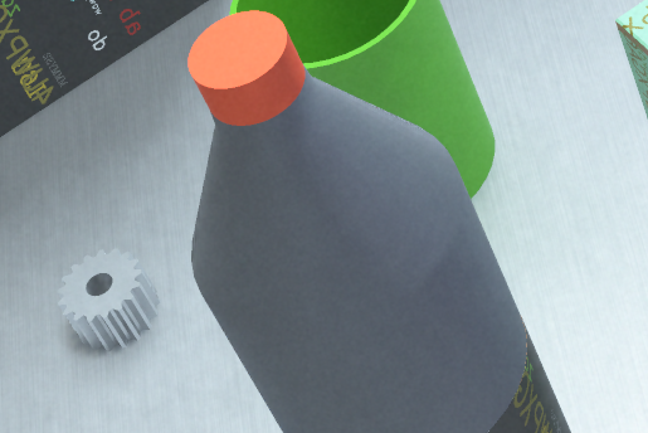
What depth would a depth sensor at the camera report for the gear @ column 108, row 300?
approximately 1004 millimetres
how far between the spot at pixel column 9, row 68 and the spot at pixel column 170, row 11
approximately 88 millimetres
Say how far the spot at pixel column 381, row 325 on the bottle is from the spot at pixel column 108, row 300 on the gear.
approximately 350 millimetres
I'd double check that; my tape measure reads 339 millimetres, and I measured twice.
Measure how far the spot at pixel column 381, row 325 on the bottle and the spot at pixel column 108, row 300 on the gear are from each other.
339 millimetres
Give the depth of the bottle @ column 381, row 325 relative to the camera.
approximately 651 millimetres
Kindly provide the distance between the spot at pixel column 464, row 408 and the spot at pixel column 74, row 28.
approximately 447 millimetres
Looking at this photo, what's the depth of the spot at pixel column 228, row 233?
approximately 650 millimetres
